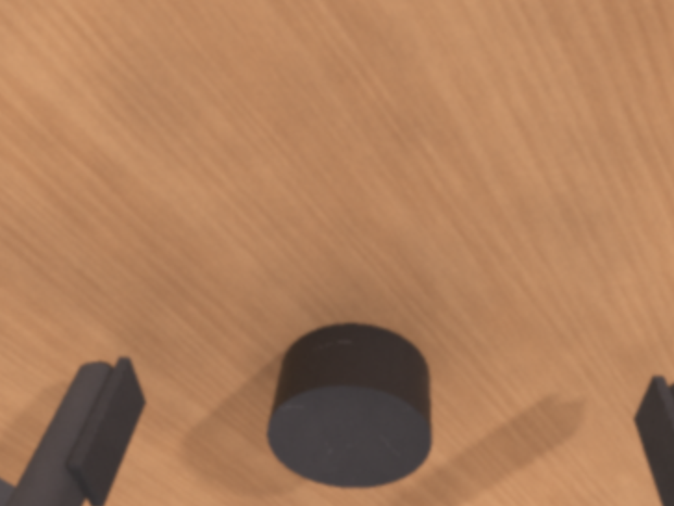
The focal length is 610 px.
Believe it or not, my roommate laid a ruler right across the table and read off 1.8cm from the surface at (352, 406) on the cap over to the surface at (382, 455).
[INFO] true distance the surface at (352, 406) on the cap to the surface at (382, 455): 1.8cm
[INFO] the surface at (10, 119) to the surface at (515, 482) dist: 15.7cm
